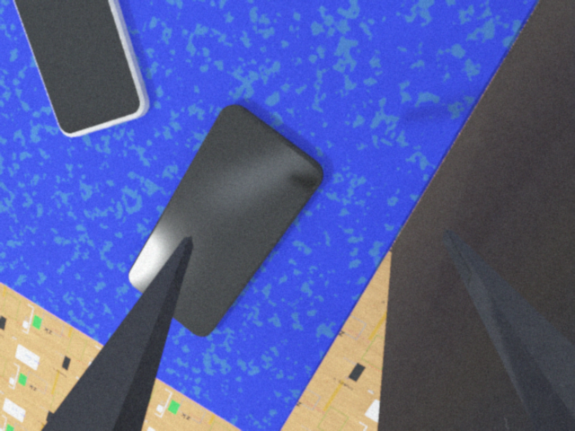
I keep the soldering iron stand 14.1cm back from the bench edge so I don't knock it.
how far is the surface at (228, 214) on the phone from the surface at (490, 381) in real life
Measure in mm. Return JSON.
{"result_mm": 185}

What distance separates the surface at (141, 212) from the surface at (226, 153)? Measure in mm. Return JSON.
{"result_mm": 82}

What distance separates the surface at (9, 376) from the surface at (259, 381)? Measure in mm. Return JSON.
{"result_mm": 1394}

